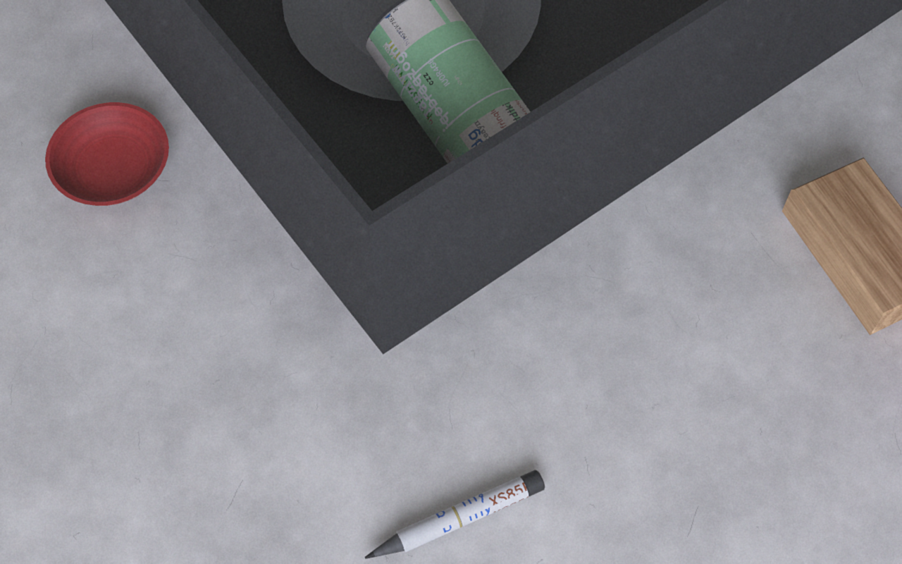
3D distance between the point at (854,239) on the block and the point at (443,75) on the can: 29.3 cm
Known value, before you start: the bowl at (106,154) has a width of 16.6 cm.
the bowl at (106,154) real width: 16.6 cm
